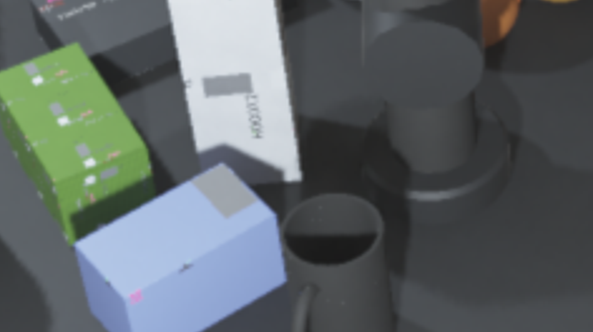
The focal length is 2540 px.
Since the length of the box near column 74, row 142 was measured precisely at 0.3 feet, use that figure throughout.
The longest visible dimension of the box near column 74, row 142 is 0.3 feet.
